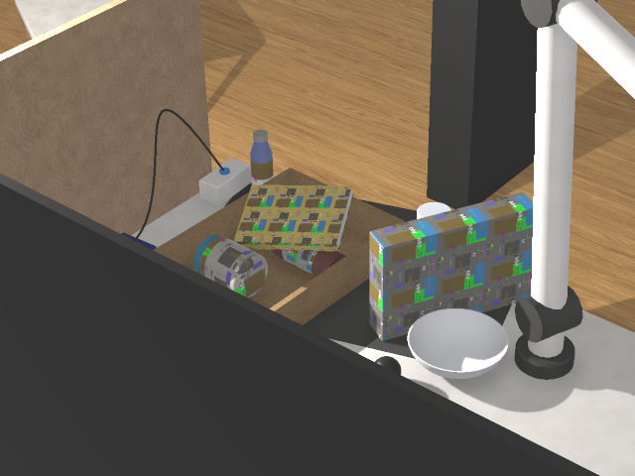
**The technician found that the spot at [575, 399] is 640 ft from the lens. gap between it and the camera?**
Roughly 7.7 ft. The 640 ft figure must have the wrong number or unit.

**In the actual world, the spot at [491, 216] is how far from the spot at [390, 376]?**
2.3 ft

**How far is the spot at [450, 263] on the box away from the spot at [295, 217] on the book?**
1.1 ft

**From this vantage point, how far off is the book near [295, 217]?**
8.6 ft

